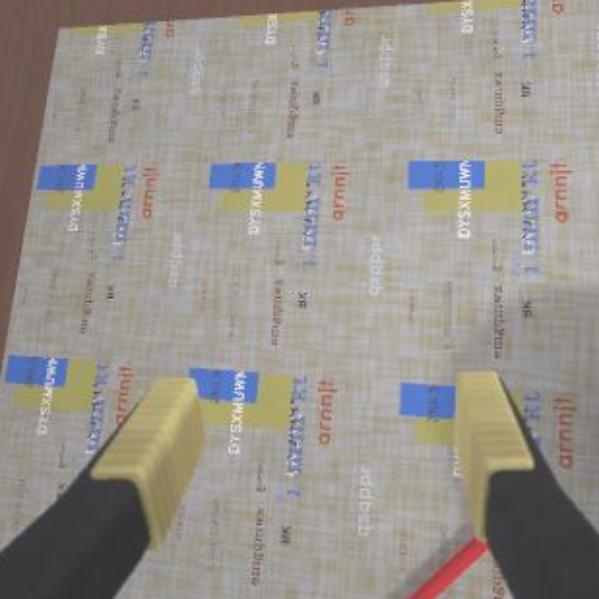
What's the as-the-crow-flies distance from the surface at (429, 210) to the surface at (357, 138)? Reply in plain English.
Just about 8.7 cm.
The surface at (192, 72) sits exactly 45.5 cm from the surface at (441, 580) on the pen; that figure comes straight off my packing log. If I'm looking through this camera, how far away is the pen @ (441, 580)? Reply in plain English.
31.9 cm from the camera.
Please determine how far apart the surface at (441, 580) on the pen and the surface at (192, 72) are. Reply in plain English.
Straight line: 45.5 cm.
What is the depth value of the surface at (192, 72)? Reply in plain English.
That's 41.3 cm.
